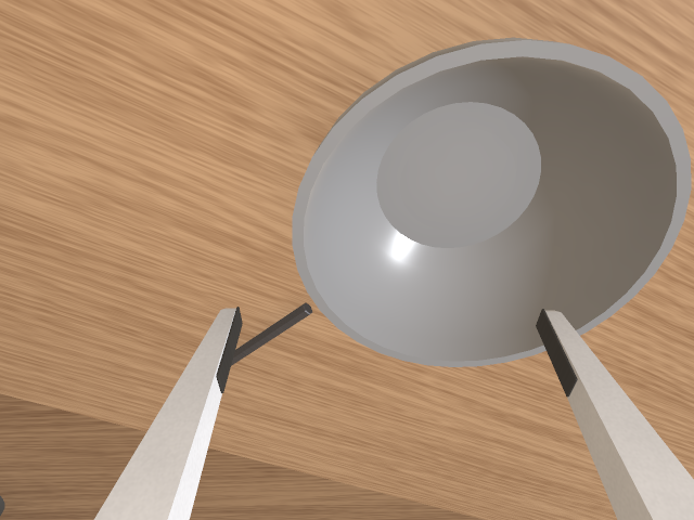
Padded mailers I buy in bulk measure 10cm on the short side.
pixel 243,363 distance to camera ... 20.8cm.
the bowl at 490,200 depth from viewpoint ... 14.7cm.
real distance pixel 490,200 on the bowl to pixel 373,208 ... 3.9cm.
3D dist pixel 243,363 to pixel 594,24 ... 18.3cm.
